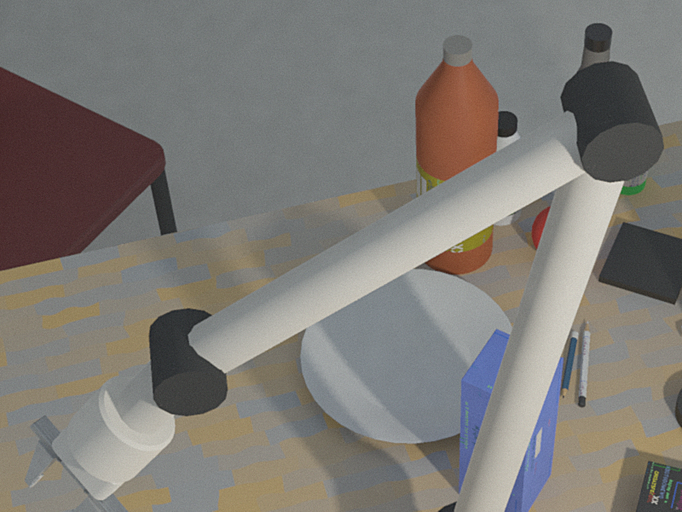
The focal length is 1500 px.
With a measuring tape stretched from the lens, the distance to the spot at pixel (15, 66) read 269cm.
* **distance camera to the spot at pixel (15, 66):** 269cm.
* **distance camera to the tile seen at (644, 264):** 144cm.
